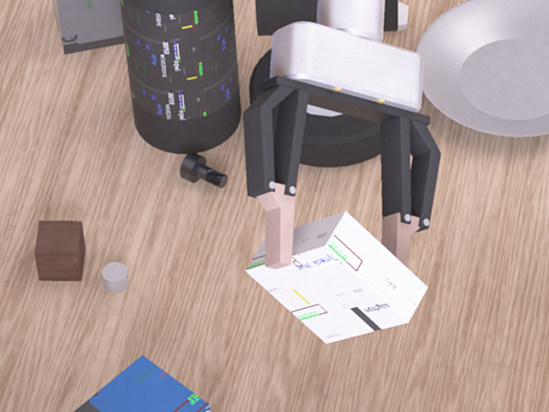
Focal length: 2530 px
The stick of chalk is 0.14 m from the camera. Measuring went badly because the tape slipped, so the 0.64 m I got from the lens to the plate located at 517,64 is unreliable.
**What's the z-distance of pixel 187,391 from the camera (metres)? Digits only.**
1.78

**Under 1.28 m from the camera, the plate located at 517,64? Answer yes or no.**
No

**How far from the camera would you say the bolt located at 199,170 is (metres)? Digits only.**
2.01

